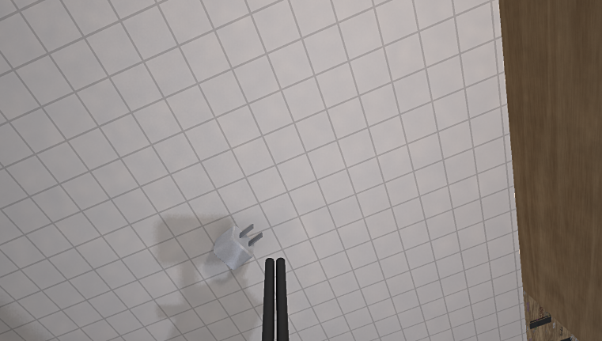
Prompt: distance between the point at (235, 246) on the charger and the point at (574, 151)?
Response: 0.582 m

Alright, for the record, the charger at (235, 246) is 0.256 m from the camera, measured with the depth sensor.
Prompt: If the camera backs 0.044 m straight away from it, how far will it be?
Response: 0.3 m

